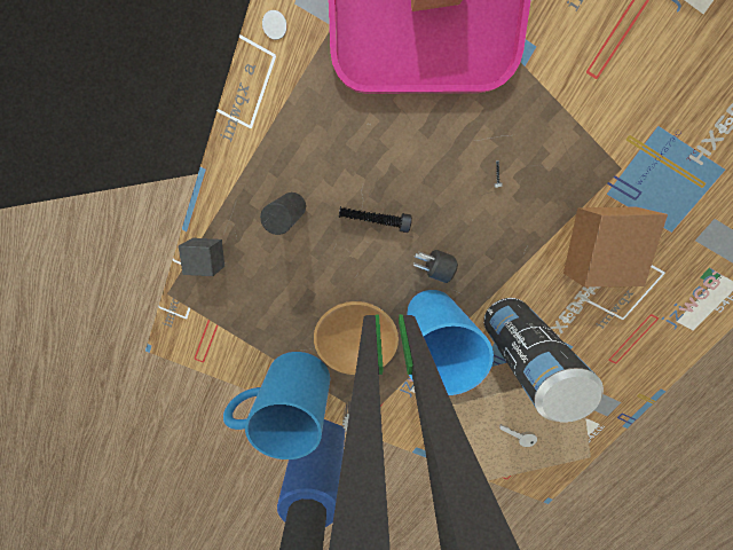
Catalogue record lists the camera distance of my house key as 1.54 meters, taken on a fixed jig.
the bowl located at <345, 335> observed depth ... 0.388 meters
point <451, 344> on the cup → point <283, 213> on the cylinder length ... 0.219 meters
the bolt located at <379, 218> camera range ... 0.328 meters
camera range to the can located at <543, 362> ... 0.269 meters
